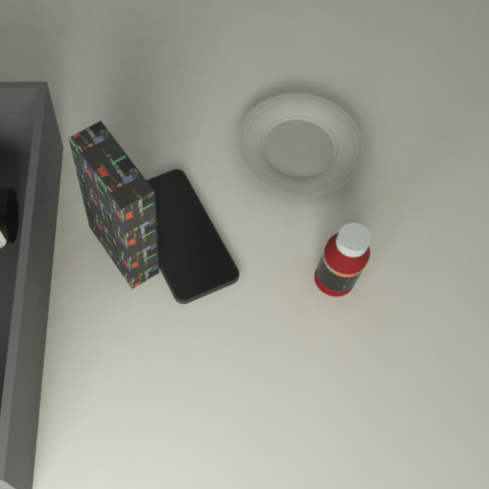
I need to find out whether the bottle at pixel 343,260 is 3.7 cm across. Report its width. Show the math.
Depth ≈ 67.8 cm
Endpoints: (323, 249), (363, 269)
Span in the image = √((363 - 323)² + (269 - 249)²) = 45 px
Focal length ≈ 700 px
Physical span = depth · span in the image / focal length = 67.8 · 45 / 700 = 4.4 cm
